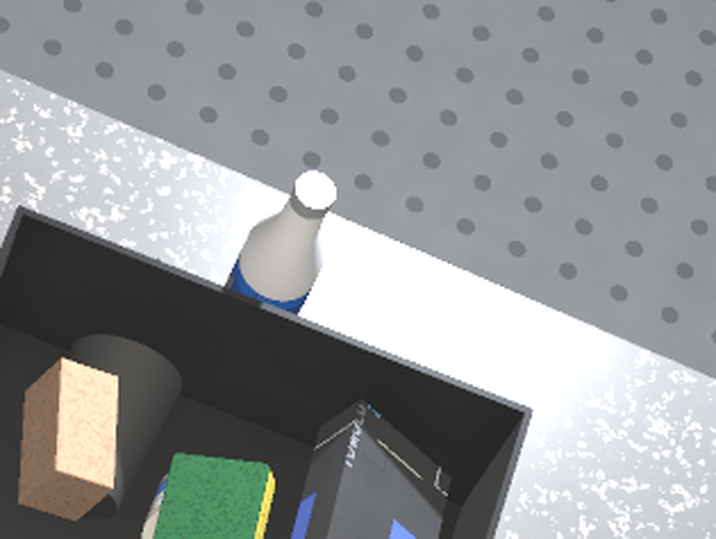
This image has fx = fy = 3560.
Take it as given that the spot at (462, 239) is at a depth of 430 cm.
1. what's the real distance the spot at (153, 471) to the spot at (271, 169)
It comes to 122 cm.
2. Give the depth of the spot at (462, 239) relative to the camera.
The camera is 430 cm from the spot at (462, 239).
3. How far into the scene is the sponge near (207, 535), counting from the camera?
289 cm.
